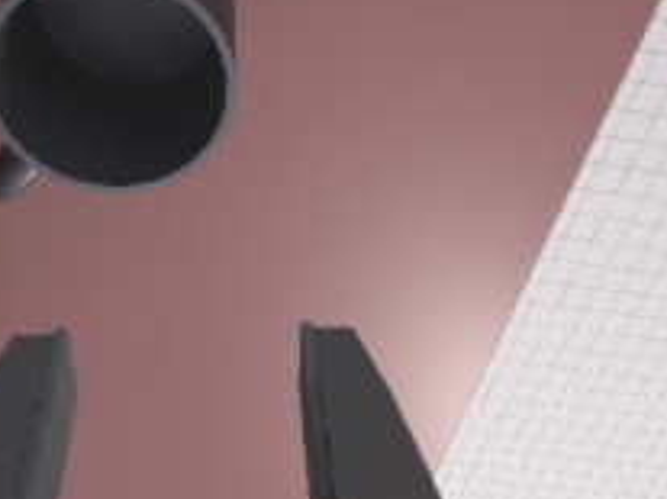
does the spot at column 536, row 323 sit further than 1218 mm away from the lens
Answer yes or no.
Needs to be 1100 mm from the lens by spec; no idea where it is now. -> Yes.
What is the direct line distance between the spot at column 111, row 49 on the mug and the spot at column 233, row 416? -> 215 mm.
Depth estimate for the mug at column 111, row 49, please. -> 323 mm.
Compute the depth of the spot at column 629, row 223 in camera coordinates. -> 1356 mm.
